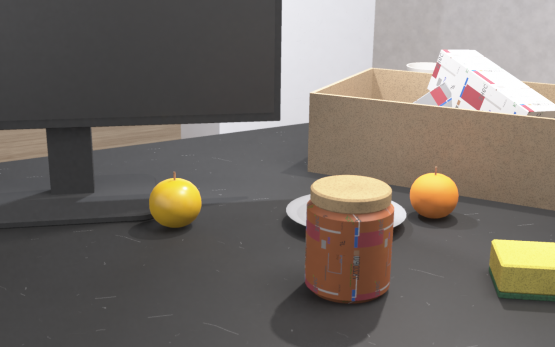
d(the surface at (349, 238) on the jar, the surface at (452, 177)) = 380 mm
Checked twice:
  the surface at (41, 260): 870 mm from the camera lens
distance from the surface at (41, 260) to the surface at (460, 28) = 3839 mm
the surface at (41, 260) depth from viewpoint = 870 mm
